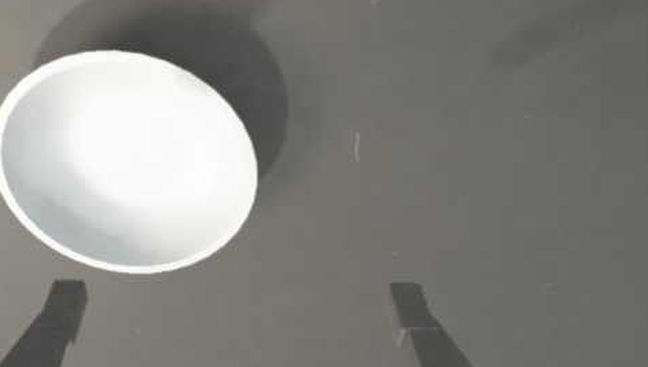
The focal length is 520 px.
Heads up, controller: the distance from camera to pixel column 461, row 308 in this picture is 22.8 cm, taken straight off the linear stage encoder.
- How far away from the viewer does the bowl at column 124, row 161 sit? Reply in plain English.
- 16.5 cm from the camera.
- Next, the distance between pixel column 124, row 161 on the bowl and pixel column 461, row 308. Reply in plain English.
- I get 14.6 cm.
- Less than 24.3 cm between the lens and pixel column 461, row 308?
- Yes
